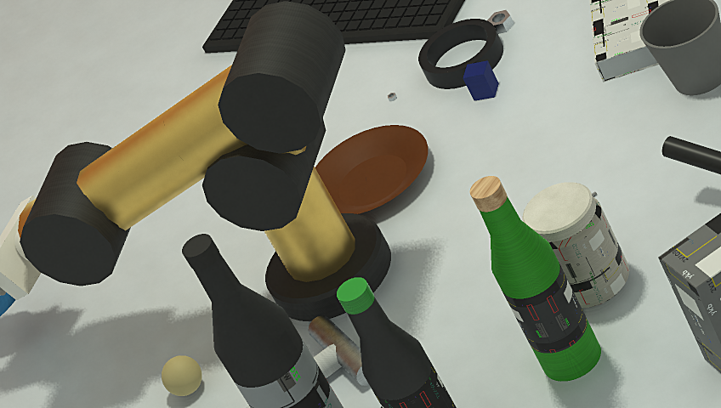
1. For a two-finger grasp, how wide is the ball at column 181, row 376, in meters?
Approximately 0.04 m
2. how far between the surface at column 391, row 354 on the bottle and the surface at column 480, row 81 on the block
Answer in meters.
Approximately 0.58 m
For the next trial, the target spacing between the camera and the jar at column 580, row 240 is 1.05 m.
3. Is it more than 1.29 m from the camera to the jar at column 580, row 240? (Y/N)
Y
